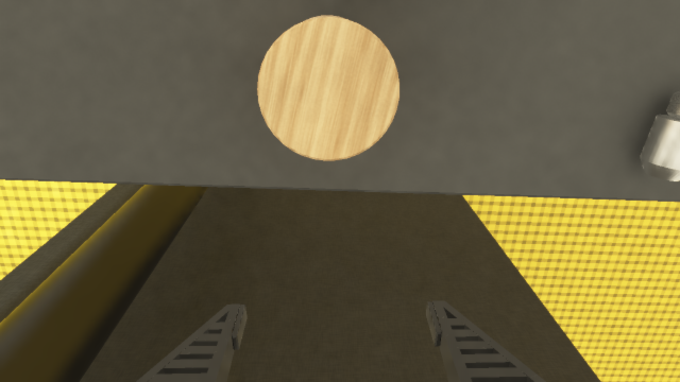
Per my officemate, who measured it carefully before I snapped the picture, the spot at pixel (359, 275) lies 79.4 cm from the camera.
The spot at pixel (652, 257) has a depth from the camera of 129.1 cm.
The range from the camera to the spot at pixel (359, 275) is 79.4 cm.
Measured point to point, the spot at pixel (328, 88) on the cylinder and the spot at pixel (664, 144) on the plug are 17.5 cm apart.
